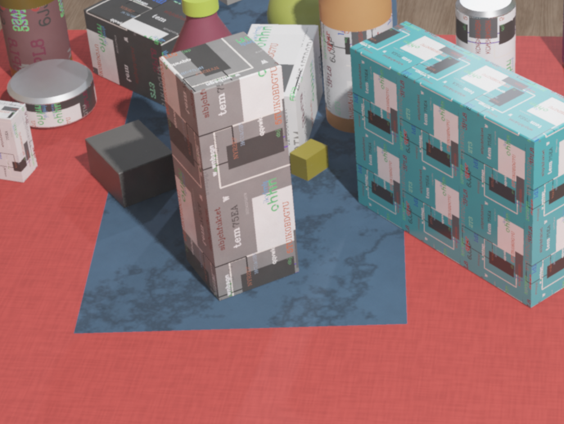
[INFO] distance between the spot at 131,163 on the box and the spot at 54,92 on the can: 0.165 m
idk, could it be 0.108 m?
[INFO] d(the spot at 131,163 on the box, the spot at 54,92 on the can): 0.165 m
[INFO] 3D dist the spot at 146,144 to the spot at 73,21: 1.906 m
